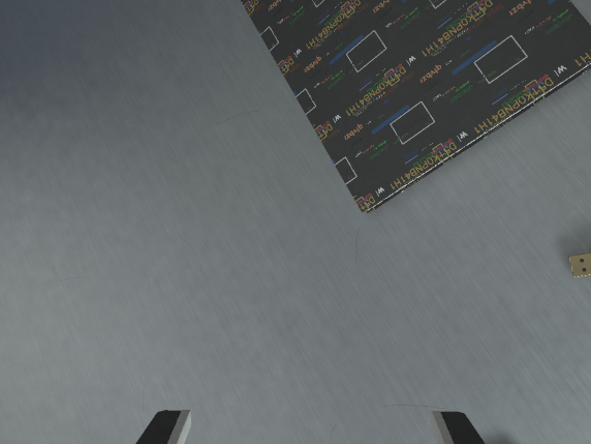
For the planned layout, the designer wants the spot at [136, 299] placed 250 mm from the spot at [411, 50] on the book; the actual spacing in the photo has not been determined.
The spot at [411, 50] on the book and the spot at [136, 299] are 320 mm apart.
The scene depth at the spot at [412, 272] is 292 mm.
